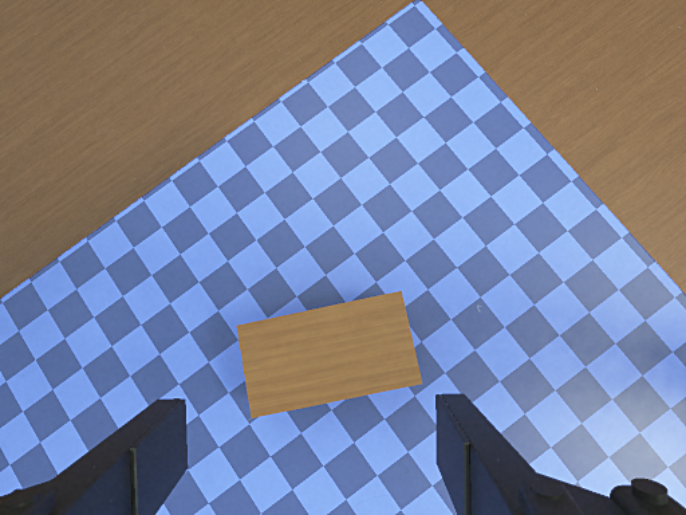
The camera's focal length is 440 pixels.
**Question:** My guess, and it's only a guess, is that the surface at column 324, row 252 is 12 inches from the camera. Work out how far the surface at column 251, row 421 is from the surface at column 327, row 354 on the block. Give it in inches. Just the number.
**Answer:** 4

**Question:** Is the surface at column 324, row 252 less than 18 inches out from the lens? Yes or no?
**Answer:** yes

